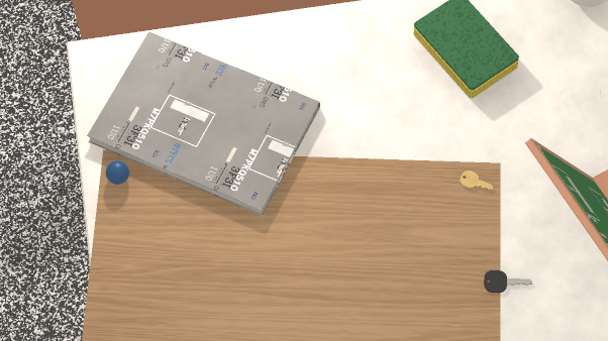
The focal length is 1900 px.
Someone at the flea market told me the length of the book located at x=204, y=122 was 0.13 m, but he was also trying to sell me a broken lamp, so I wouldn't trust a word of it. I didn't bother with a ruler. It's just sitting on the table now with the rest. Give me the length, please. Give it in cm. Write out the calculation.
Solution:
Depth ~ 211.7 cm
Opposite edges: (117, 85), (292, 159)
Apparent size = sqrt((292 - 117)**2 + (159 - 85)**2) = 190 px
Real size = depth * apparent size / focal length = 211.7 * 190 / 1900 = 21.2 cm
